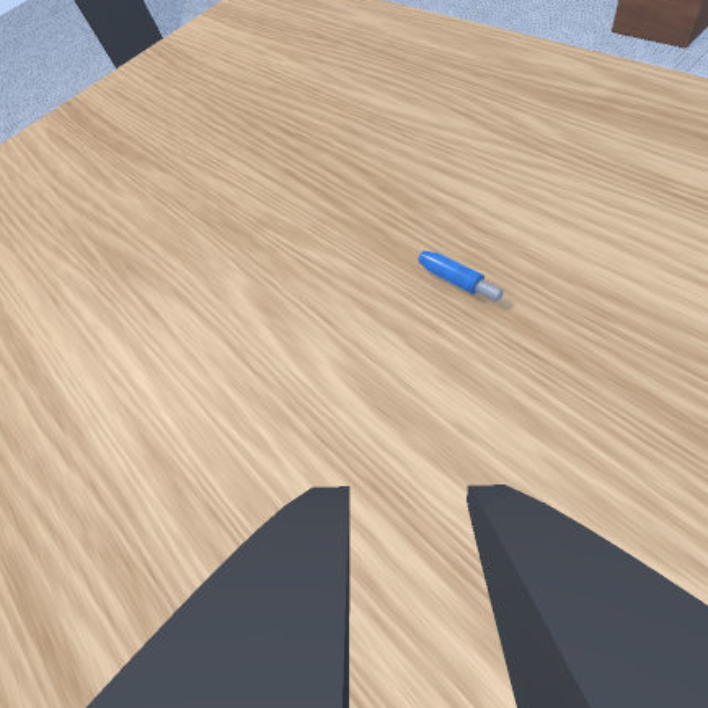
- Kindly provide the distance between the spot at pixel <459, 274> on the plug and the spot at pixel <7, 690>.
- Around 22 cm, point to point.
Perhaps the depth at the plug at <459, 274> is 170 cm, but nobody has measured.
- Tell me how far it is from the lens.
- Roughly 20 cm.
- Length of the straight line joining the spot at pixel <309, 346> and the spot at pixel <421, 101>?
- About 17 cm.
